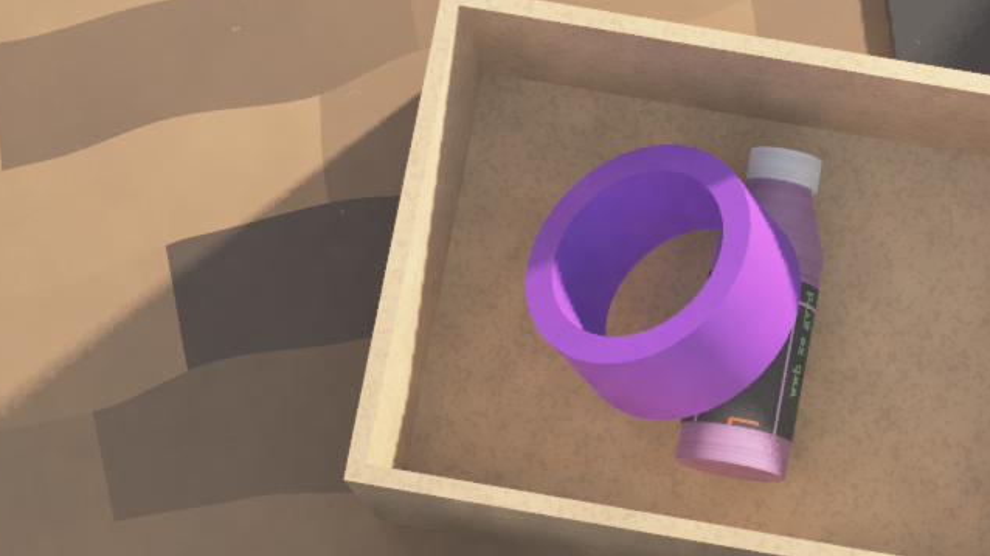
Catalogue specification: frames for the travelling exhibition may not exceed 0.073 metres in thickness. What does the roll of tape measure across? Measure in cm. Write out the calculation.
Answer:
Distance from the camera ~ 172.2 cm
Edges: (571, 365), (756, 200)
Span in the image = sqrt((756 - 571)**2 + (365 - 200)**2) = 248 px
Focal length ~ 4360 px
True span = distance from the camera * span in the image / focal length = 172.2 * 248 / 4360 = 9.8 cm
